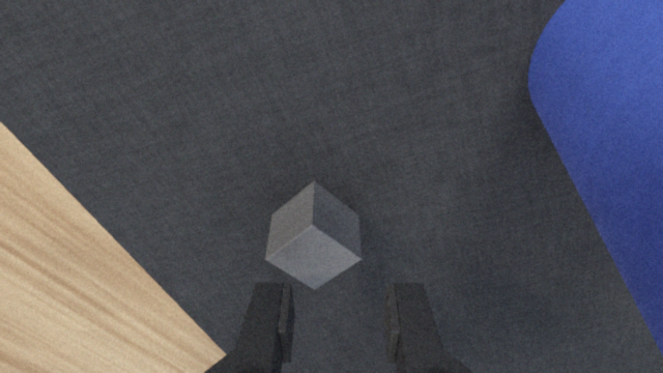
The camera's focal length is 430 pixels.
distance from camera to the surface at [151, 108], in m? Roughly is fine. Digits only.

0.12

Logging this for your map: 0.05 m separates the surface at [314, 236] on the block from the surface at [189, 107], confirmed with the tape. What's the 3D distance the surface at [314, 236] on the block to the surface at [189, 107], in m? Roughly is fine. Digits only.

0.05

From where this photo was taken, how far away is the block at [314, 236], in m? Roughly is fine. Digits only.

0.12

